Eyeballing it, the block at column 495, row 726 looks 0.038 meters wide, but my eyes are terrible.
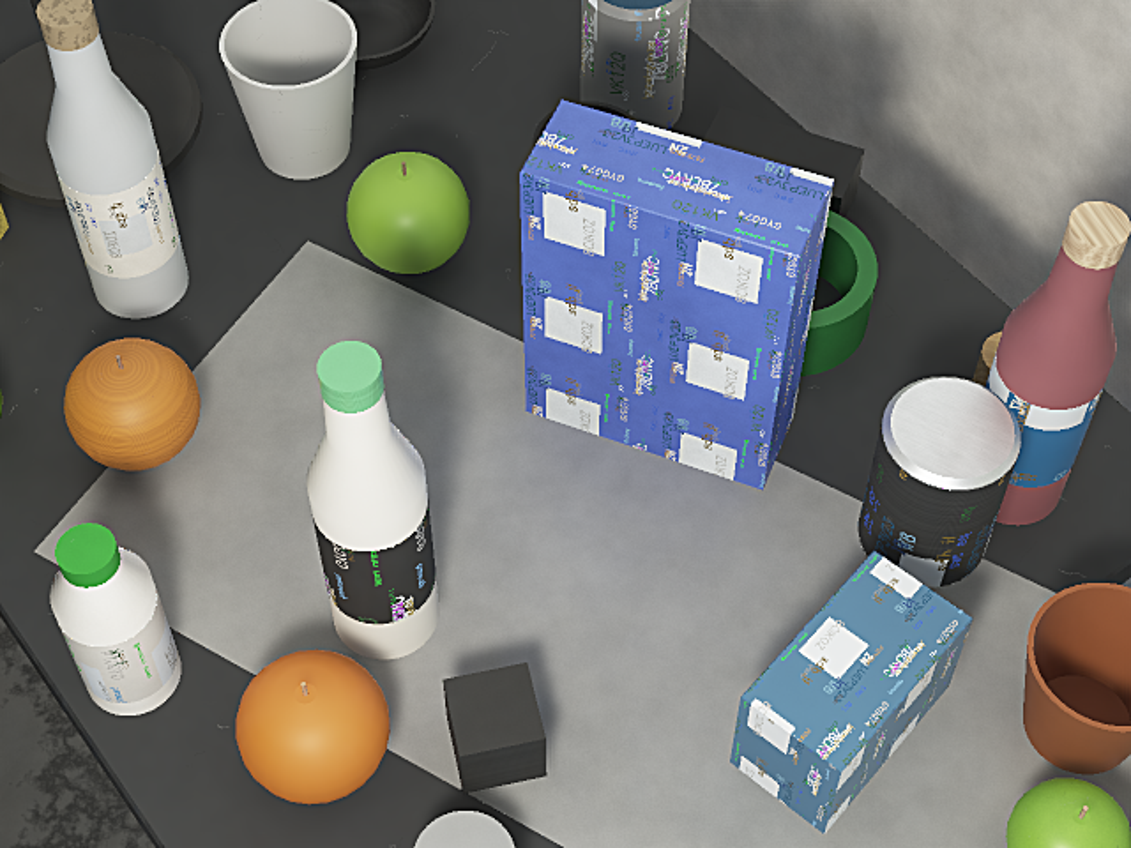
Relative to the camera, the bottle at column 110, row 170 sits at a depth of 1.088 meters.
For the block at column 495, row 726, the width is 0.047 meters.
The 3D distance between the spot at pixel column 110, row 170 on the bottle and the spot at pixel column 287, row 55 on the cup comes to 0.213 meters.
